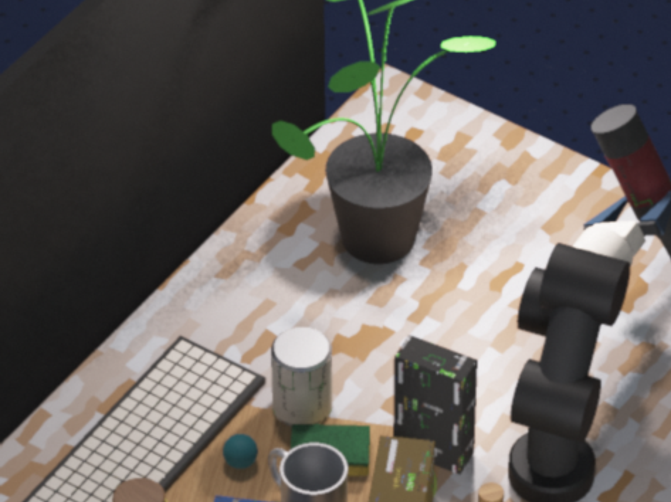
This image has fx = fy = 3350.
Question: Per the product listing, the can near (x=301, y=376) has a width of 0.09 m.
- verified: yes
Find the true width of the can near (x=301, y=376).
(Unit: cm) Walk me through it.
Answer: Real span ≈ 9.0 cm (given)
There's nothing to calculate: the width is 9.0 cm.
